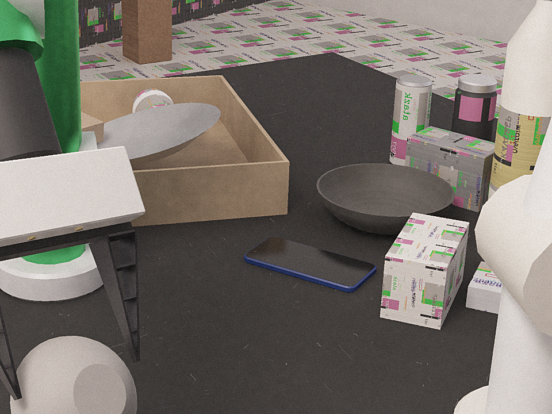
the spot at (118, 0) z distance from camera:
450 cm.
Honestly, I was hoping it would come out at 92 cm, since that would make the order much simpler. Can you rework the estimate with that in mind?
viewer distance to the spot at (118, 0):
450 cm.
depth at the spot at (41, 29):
66.4 cm.
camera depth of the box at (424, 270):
109.9 cm.
